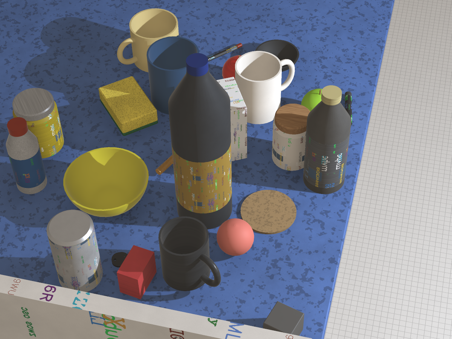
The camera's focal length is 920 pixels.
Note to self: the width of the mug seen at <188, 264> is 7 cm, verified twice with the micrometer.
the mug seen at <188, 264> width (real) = 7 cm.
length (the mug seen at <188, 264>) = 11 cm.
